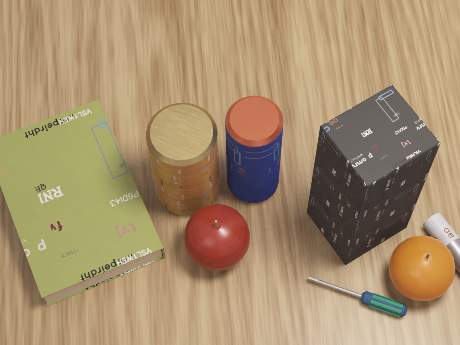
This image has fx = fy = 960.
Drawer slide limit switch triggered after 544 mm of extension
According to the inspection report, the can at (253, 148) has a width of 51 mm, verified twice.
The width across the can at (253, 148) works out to 51 mm.
